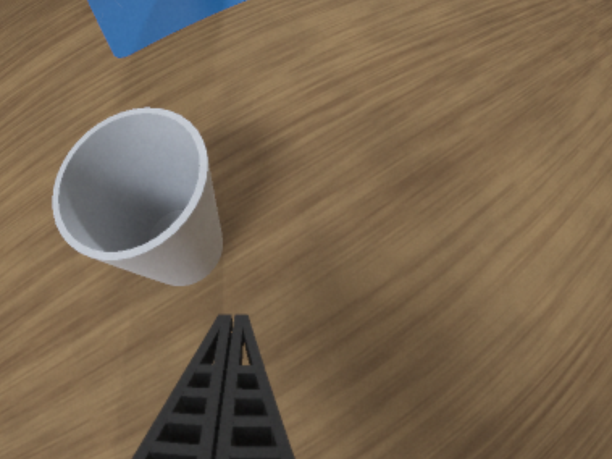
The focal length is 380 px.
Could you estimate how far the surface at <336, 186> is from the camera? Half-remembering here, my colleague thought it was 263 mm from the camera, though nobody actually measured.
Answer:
About 222 mm.
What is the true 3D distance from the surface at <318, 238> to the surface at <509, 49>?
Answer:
About 240 mm.
